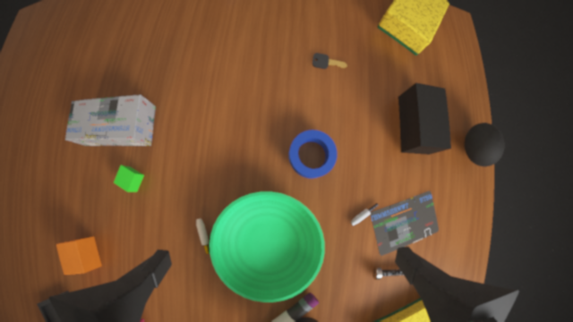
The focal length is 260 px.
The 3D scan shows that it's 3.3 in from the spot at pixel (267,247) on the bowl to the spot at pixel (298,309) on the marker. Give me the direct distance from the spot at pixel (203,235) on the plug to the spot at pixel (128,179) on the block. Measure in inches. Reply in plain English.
Between the spot at pixel (203,235) on the plug and the spot at pixel (128,179) on the block, the distance is 4.5 in.
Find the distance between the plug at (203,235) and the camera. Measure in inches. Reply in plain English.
The camera sees the plug at (203,235) at a depth of 11.3 in.
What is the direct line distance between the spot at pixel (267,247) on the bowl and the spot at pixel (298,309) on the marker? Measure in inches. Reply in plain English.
In the real scene, the spot at pixel (267,247) on the bowl and the spot at pixel (298,309) on the marker are separated by 3.3 in, point to point.
